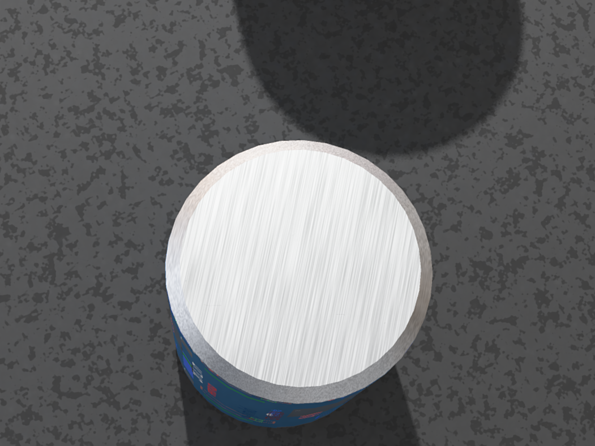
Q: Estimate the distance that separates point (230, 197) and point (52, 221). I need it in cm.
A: 12.7 cm
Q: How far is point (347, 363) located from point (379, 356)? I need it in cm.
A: 0.9 cm
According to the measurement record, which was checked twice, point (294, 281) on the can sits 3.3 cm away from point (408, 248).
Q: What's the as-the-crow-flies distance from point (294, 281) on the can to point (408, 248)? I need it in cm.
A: 3.3 cm
